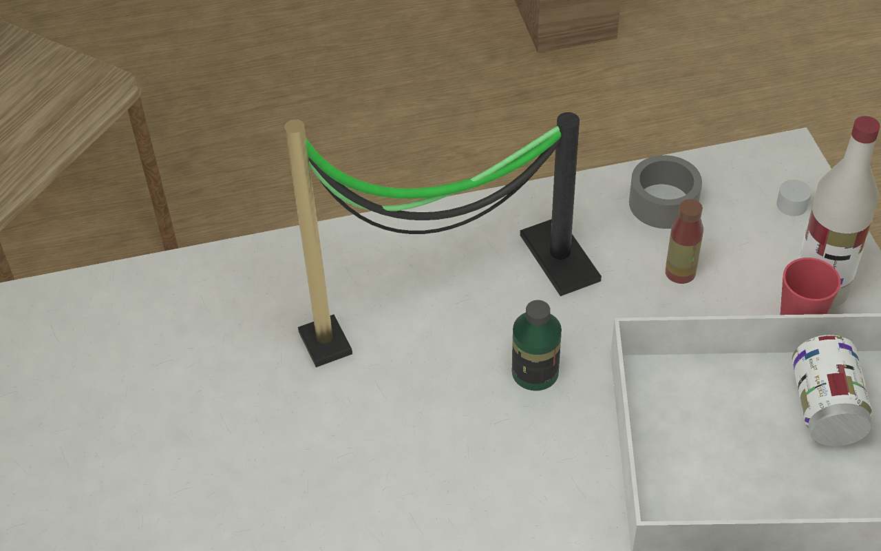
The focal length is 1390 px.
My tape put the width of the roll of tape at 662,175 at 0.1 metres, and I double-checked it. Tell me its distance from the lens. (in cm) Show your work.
True size = 10.0 cm (your figure)
Edge pixels: (630, 186), (699, 197)
Apparent size = sqrt((699 - 630)**2 + (197 - 186)**2) = 70 px
Depth = focal length * true size / apparent size = 1390 * 10.0 / 70 = 198.6 cm
